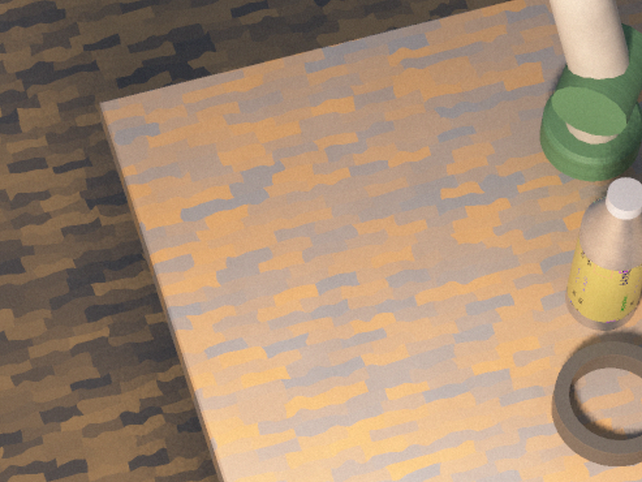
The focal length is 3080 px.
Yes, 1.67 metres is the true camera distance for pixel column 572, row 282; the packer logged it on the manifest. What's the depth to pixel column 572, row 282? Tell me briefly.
Depth: 1.67 metres.
